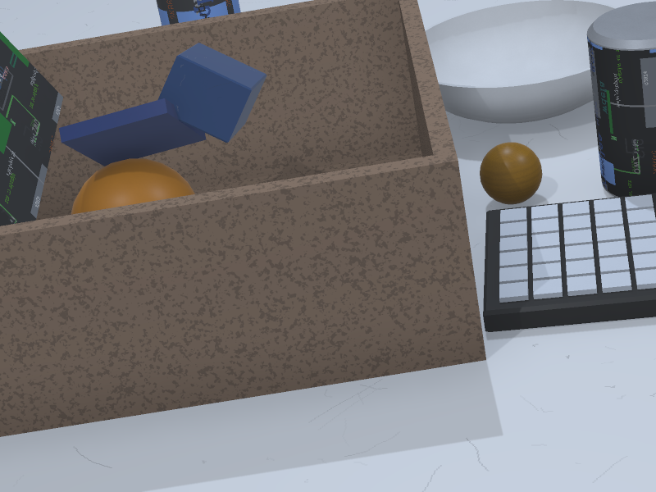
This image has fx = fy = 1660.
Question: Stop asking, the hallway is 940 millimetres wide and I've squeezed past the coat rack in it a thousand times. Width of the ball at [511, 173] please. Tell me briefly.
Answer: Maybe 39 millimetres.

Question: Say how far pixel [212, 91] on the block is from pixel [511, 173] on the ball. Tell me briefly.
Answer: I get 201 millimetres.

